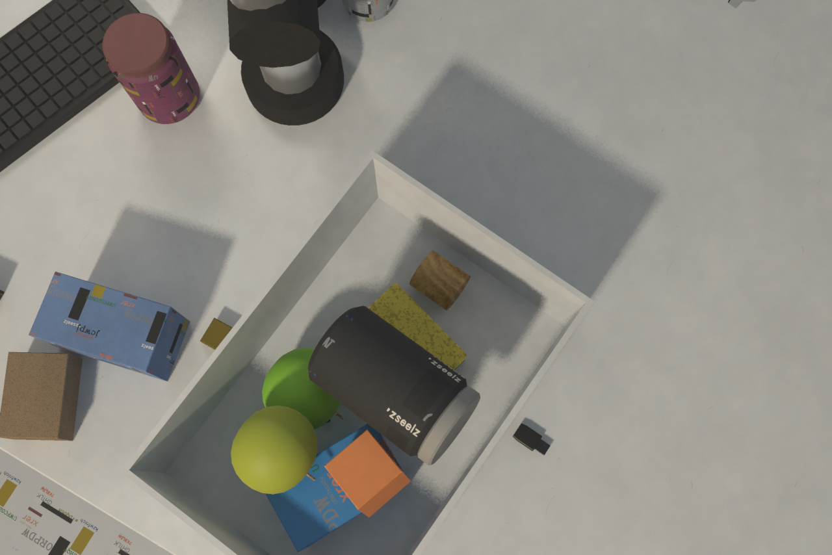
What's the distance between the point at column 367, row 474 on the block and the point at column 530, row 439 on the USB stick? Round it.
~20 cm
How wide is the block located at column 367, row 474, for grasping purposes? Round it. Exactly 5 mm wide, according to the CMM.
About 5 cm, going by the photo. Is 5 mm a typo?
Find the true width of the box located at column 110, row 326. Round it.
~7 cm
